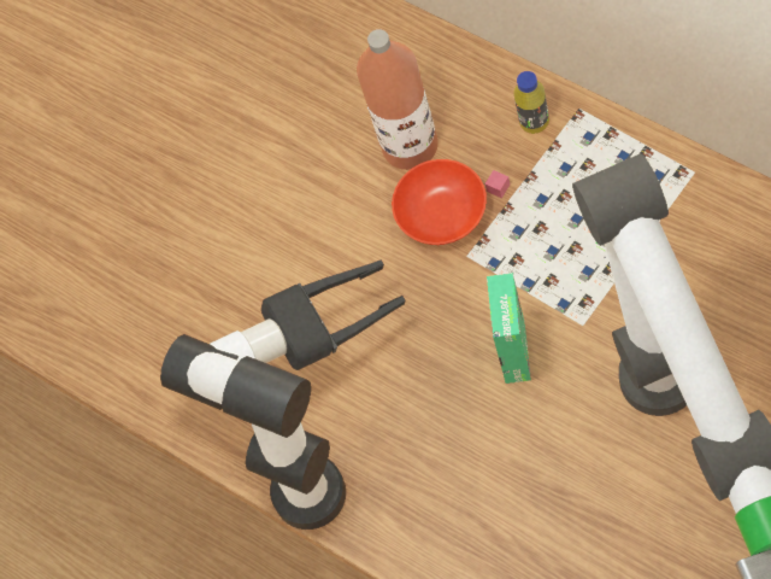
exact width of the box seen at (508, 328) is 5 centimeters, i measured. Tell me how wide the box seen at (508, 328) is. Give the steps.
Actual span ~ 5.0 cm (your figure)
No estimate is needed, so the answer is 5.0 cm.
